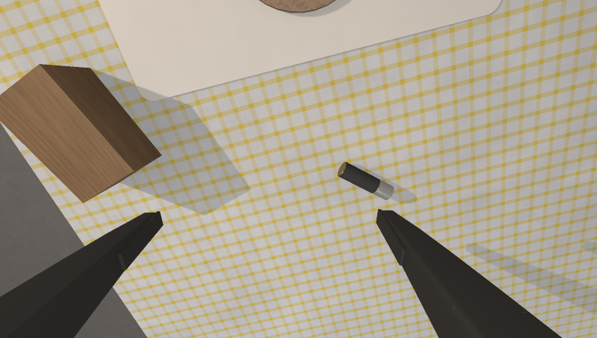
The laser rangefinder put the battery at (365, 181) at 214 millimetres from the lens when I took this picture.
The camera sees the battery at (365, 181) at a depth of 214 millimetres.
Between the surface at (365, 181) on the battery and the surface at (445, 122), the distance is 87 millimetres.
